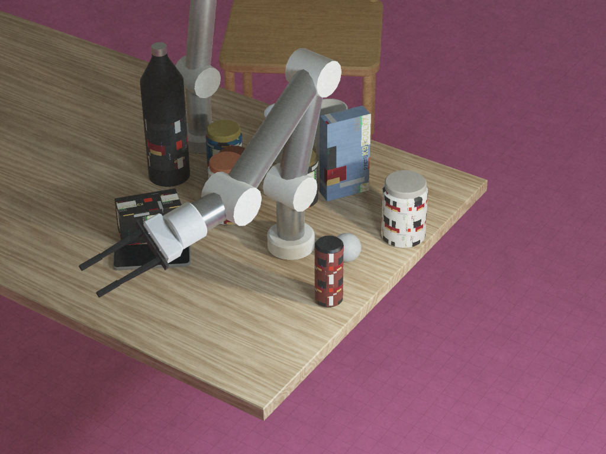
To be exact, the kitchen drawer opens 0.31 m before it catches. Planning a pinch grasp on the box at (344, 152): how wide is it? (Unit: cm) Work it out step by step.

Distance ≈ 272.7 cm
Opposite edges: (319, 153), (369, 153)
Apparent span = 369 − 319 = 50 px
Focal length ≈ 1340 px
True span = distance × apparent span / focal length = 272.7 × 50 / 1340 = 10.2 cm
